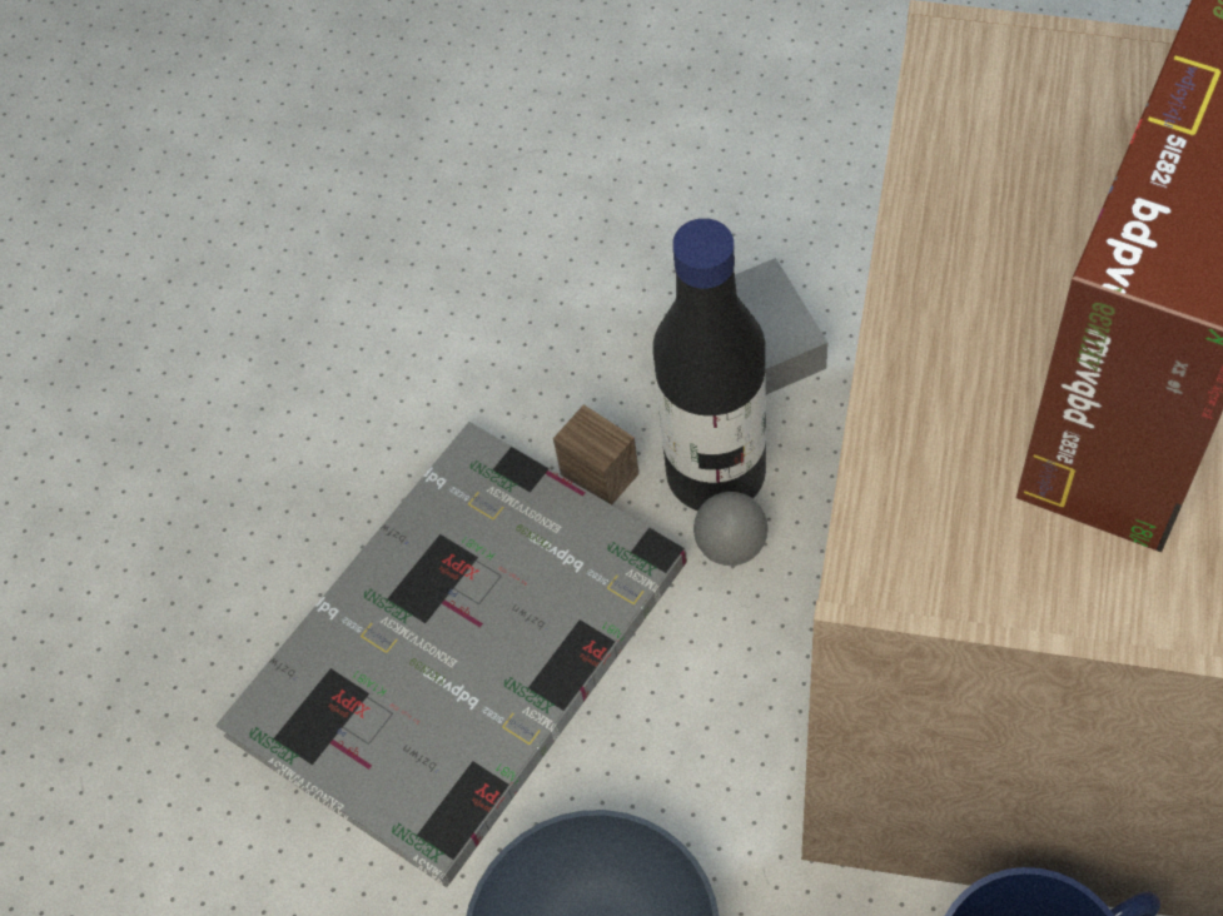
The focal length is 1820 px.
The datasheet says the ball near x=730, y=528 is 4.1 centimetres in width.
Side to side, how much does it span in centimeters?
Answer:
4.1 centimetres
